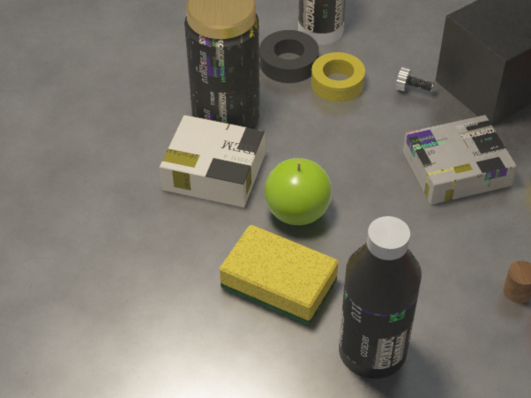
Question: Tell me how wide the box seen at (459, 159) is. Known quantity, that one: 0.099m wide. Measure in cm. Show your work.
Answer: Actual size ≈ 9.9 cm (as stated)
So the width is 9.9 cm.
